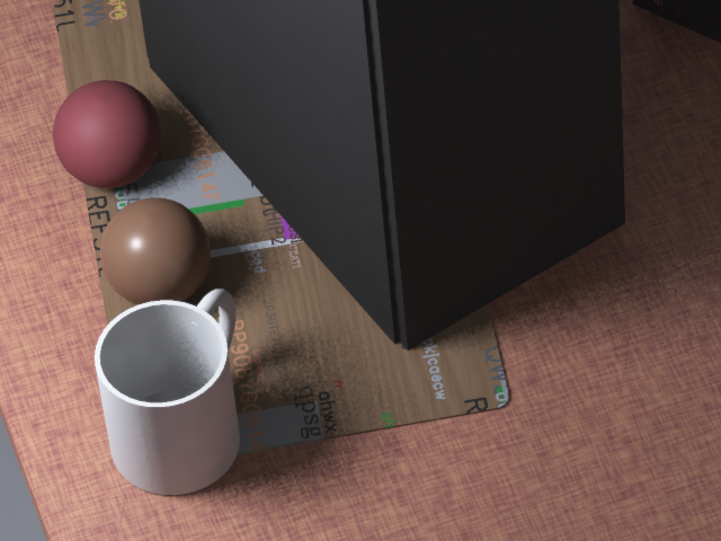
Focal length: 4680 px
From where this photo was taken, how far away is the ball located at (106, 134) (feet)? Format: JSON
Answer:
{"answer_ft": 9.3}
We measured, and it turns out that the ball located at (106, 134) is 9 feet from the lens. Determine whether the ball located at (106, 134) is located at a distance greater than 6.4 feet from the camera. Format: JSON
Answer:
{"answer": true}
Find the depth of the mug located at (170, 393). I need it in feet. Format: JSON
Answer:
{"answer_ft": 8.8}
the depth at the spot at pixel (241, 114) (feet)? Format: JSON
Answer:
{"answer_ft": 9}
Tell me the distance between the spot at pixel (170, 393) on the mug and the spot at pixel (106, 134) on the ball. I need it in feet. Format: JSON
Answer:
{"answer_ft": 0.5}
